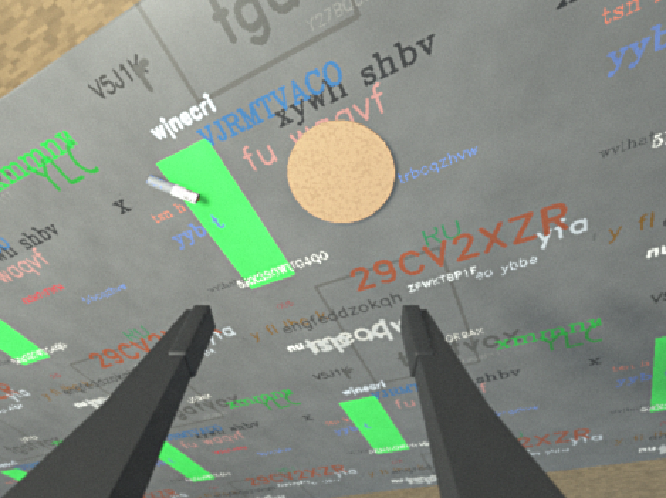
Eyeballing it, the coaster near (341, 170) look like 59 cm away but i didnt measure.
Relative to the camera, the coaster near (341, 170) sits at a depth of 27.8 cm.
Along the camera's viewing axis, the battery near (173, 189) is 29.3 cm out.
